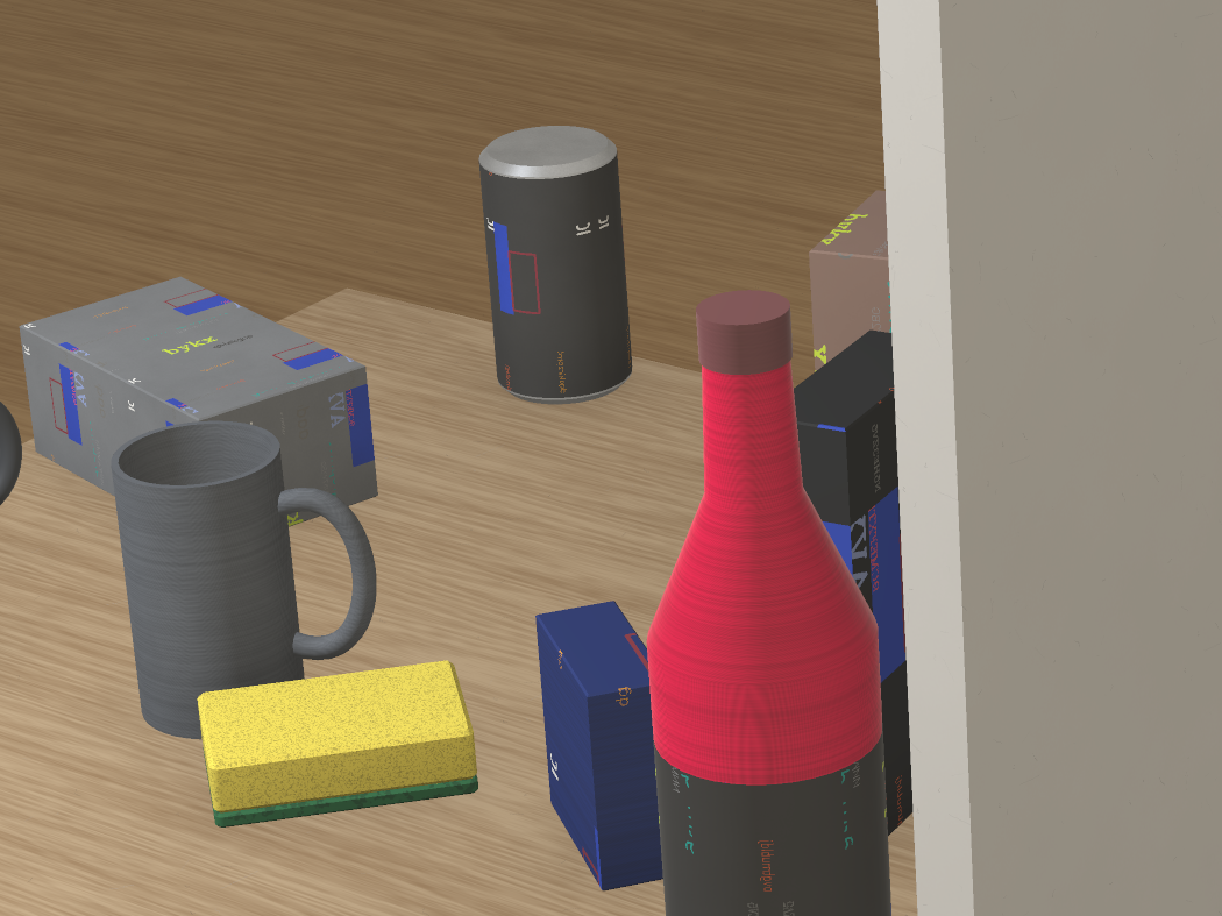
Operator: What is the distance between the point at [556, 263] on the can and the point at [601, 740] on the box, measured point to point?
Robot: approx. 0.48 m
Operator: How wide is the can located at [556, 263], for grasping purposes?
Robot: approx. 0.07 m
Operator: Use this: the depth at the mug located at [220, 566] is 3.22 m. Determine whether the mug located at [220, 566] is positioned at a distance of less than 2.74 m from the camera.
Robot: no
